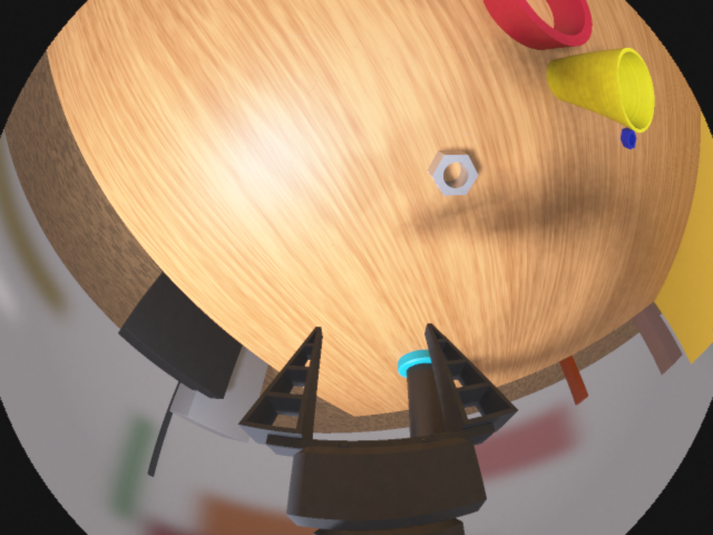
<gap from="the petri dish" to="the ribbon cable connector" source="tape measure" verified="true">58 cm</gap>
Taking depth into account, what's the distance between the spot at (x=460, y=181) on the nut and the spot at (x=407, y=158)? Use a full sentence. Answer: Between the spot at (x=460, y=181) on the nut and the spot at (x=407, y=158), the distance is 5.5 cm.
